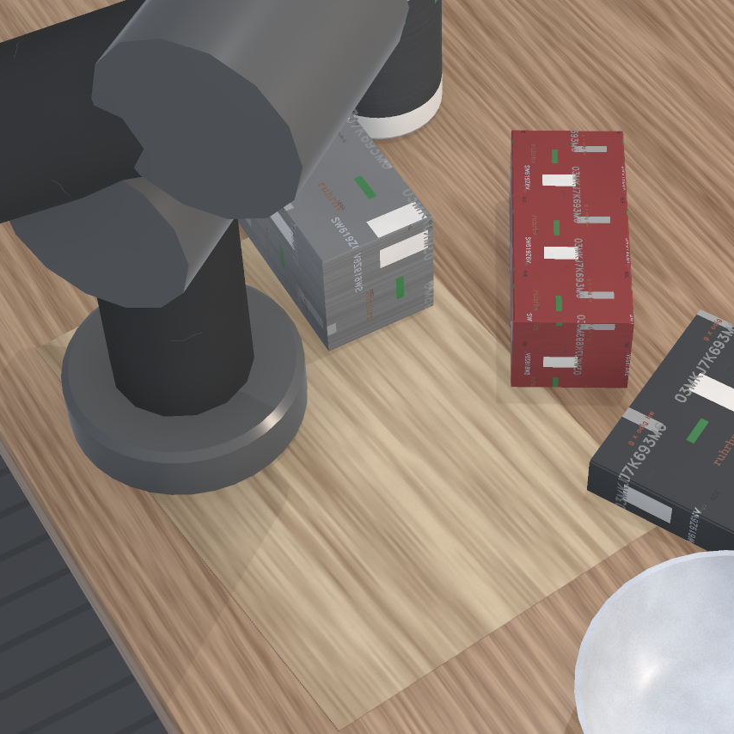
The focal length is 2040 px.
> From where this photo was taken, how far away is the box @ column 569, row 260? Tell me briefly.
Somewhere near 1.062m.
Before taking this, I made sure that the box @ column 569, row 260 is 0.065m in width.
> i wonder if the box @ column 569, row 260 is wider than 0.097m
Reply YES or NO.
NO
